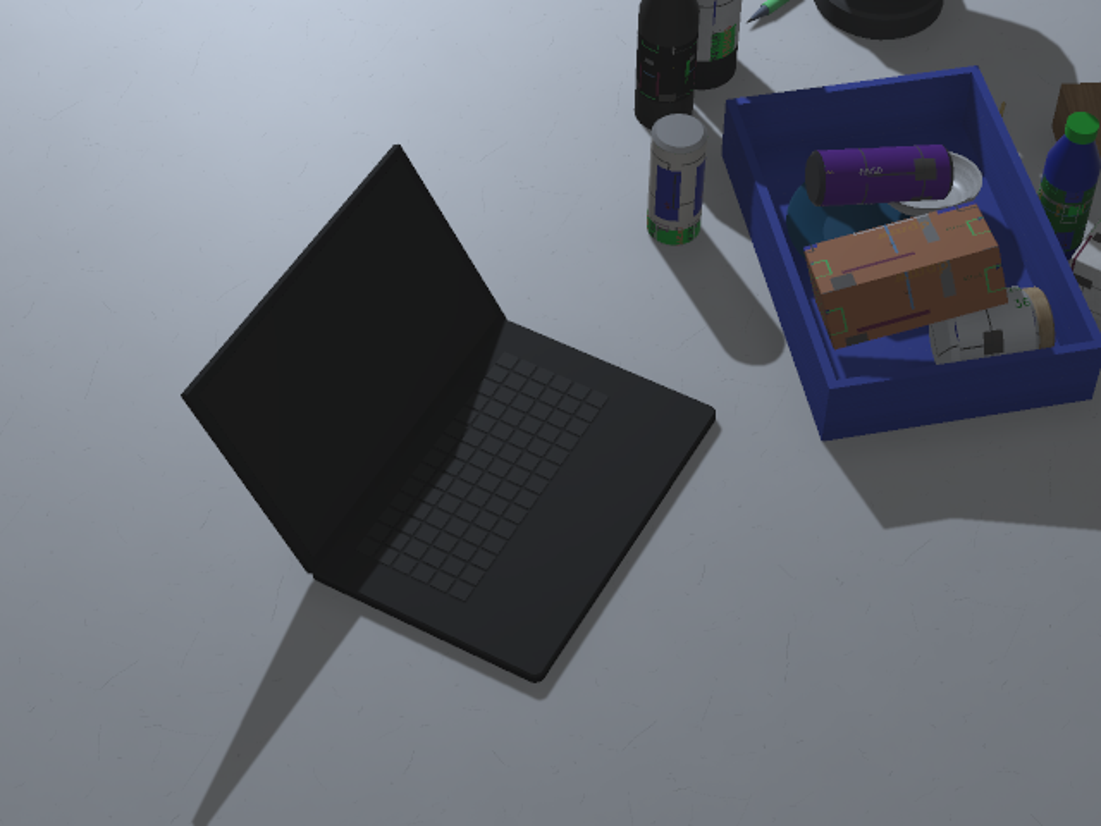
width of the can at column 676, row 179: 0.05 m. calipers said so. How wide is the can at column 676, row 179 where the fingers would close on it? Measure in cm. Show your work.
Real size = 5.0 cm (as stated)
No estimate is needed, so the answer is 5.0 cm.
